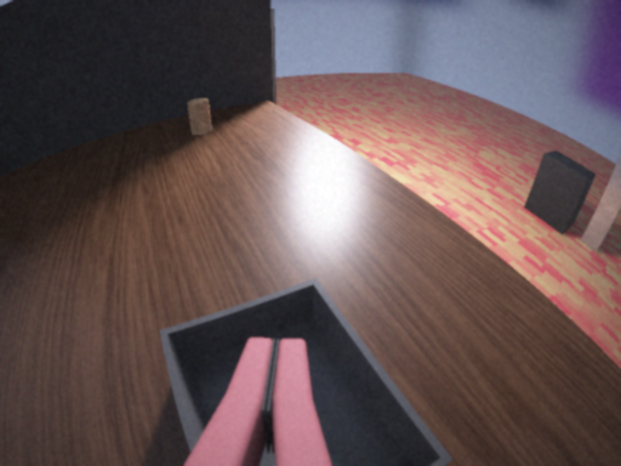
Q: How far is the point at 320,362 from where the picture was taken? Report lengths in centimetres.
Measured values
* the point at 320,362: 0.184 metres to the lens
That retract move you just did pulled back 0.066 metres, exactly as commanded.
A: The answer is 18.4 cm.
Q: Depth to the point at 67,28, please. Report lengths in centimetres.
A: It's 38.5 cm away.
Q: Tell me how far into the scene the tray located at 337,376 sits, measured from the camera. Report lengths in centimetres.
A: It's 17.6 cm away.
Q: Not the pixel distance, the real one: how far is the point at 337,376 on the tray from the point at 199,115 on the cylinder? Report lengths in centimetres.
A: I get 48.5 cm.
